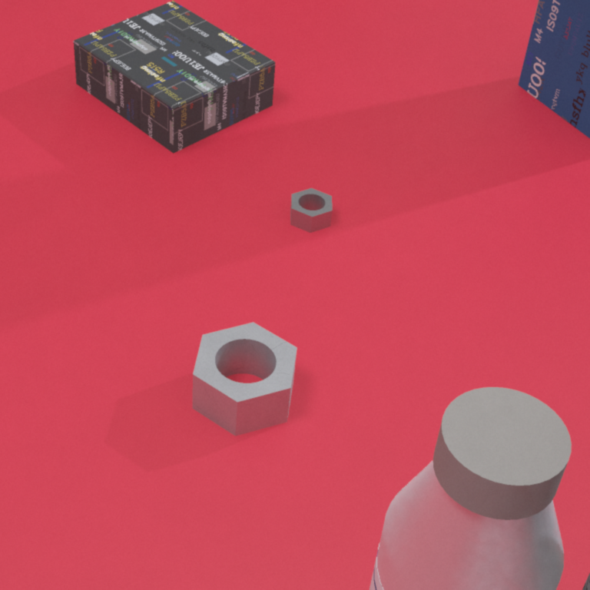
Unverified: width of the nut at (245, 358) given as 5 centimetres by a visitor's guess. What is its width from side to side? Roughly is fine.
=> ~4 centimetres.
